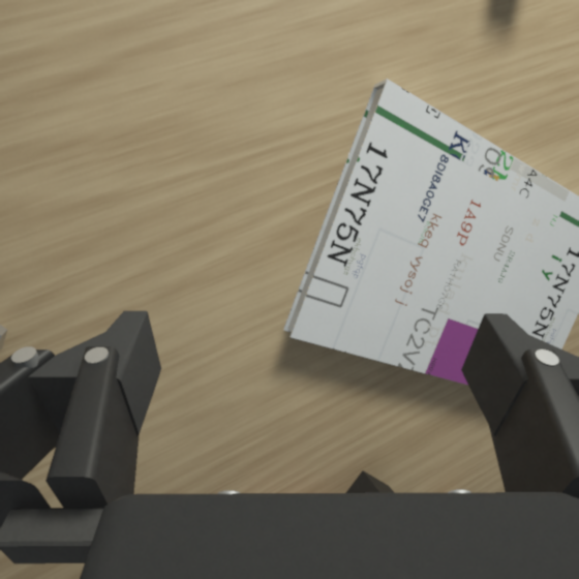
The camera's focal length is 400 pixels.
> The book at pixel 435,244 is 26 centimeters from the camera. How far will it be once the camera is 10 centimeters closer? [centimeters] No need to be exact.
16 centimeters
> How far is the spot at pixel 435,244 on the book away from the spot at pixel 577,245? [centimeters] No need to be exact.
about 13 centimeters
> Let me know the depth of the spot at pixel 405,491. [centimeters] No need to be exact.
about 32 centimeters
